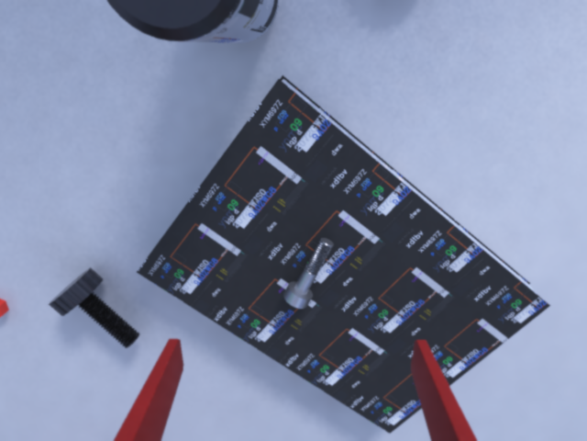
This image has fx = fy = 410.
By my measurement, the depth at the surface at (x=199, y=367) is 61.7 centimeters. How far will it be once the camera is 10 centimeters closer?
It works out to 51.7 centimeters.

